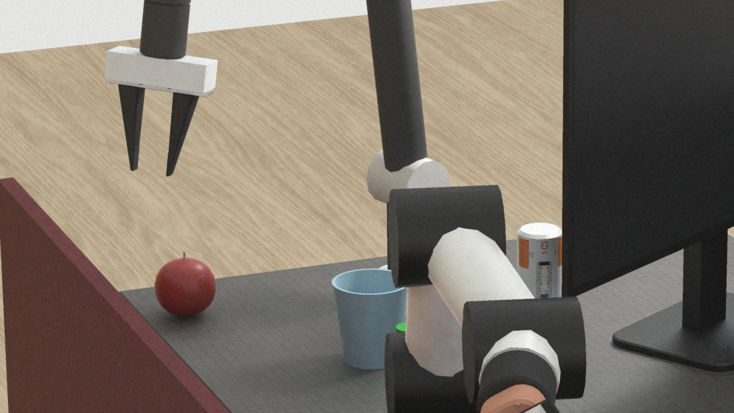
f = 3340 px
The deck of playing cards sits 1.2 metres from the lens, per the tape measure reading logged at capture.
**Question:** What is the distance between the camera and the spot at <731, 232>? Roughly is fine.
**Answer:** About 7 metres from the camera.

